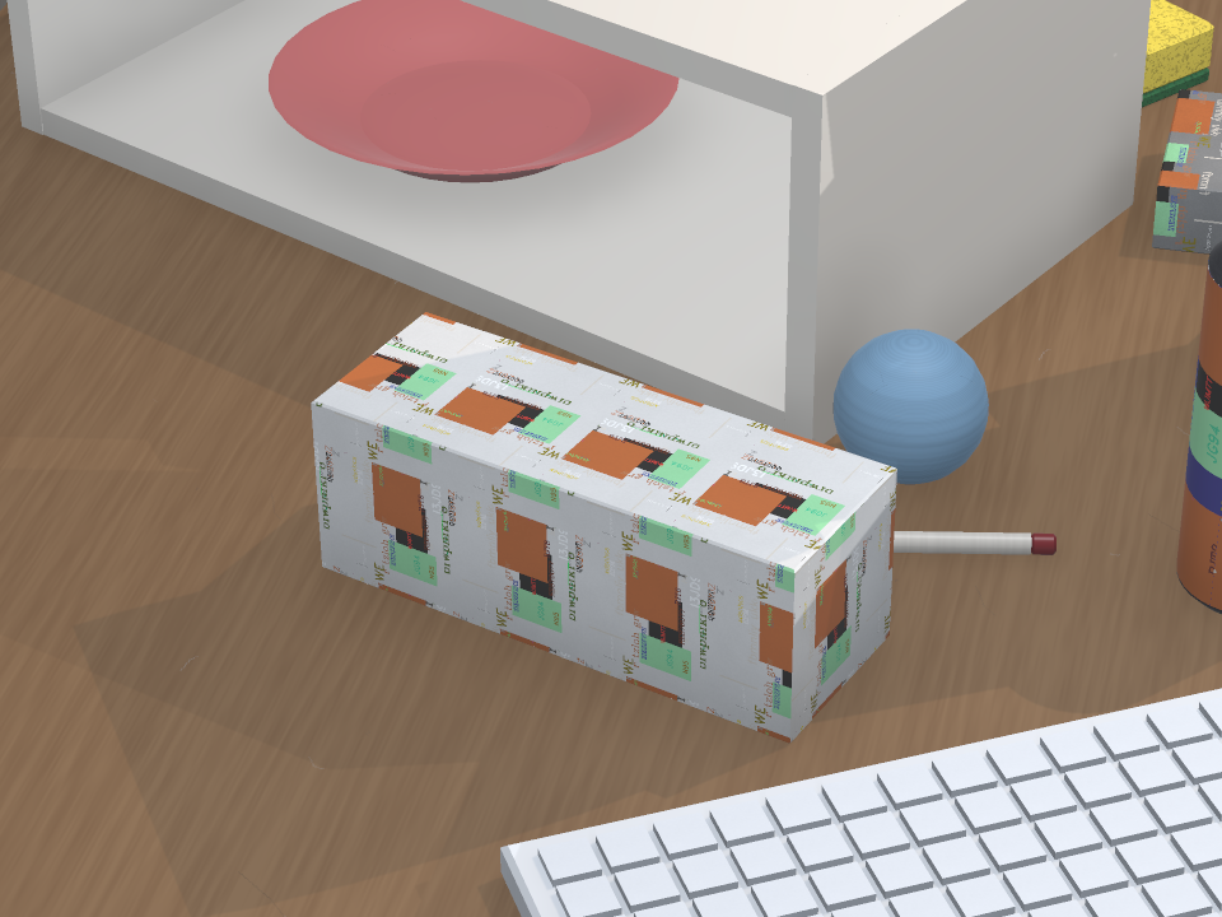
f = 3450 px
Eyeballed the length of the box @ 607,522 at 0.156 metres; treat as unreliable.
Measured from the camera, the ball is 1.232 metres away.
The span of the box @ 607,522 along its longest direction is 0.21 metres.
